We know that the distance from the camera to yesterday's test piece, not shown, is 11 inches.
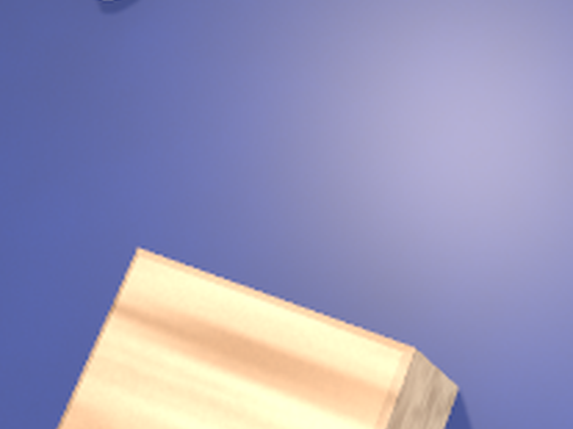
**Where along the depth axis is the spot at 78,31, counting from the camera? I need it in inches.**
Roughly 10 inches from the viewpoint.

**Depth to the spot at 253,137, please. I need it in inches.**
Estimated at 9.2 inches.

